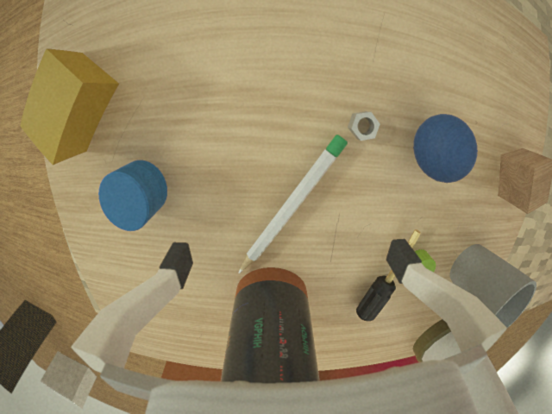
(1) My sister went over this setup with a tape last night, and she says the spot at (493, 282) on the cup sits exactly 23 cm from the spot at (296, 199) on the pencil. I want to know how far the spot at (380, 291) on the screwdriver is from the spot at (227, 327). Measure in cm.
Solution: ~19 cm
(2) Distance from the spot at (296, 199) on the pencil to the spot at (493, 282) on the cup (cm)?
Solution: 23 cm
